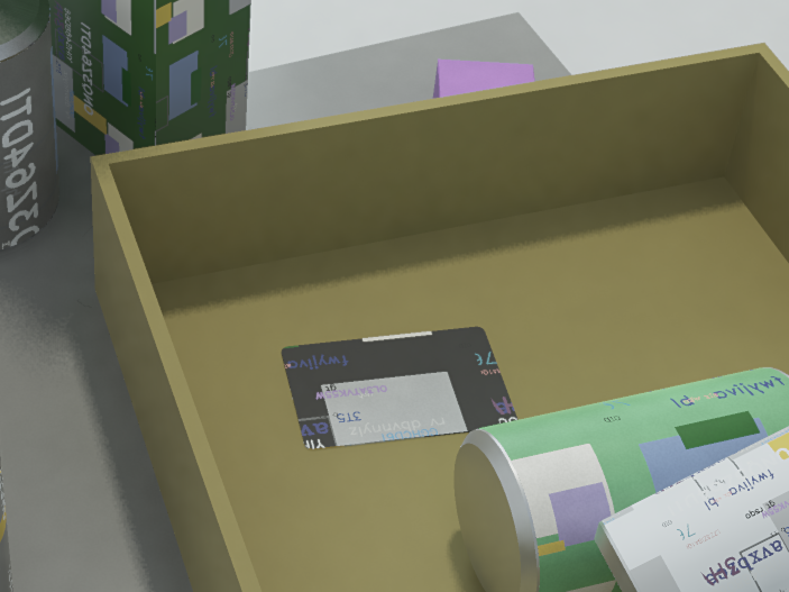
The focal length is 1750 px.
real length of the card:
8.5 centimetres
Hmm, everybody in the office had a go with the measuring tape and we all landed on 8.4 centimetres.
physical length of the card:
8.4 centimetres
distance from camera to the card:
69 centimetres
